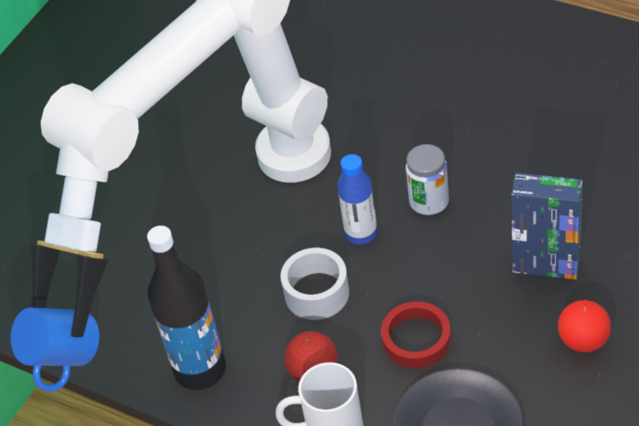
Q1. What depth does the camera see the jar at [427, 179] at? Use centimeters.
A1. 219 cm

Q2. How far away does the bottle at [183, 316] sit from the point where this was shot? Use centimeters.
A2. 196 cm

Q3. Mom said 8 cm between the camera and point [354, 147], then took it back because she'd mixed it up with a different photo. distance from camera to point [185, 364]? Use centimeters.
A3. 205 cm

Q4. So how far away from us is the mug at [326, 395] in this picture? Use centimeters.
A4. 202 cm

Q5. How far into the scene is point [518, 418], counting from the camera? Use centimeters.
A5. 198 cm

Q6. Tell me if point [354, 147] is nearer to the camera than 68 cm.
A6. no

